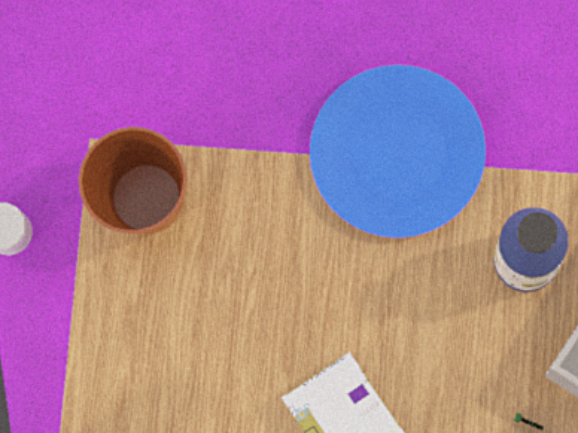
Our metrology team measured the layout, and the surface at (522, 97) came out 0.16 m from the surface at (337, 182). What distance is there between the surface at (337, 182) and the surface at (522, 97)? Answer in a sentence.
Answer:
I'll go with the given 0.16 m.
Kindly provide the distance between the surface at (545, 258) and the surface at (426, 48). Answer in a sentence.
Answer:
I get 0.23 m.
